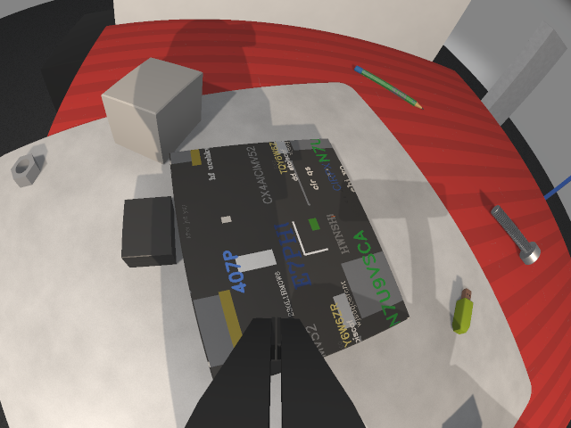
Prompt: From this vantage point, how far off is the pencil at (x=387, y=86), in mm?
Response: 367

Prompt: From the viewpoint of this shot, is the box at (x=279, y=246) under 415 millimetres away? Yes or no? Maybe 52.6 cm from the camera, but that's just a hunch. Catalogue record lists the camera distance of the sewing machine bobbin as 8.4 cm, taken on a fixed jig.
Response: Yes.

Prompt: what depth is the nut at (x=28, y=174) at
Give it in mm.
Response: 160

